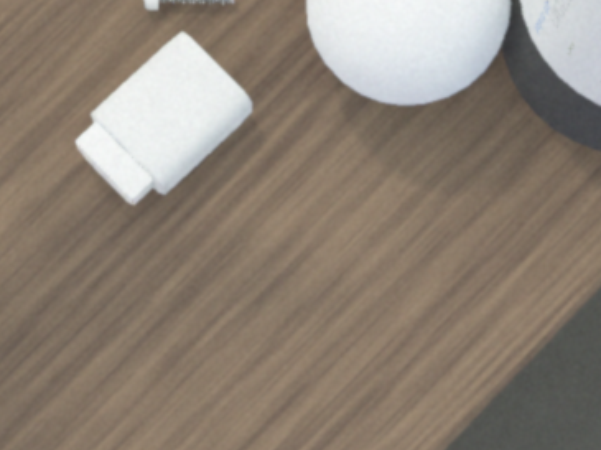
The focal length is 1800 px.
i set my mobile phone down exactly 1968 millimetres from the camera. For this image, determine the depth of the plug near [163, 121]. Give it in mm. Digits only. 509
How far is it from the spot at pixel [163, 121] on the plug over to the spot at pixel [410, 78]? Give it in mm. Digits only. 72
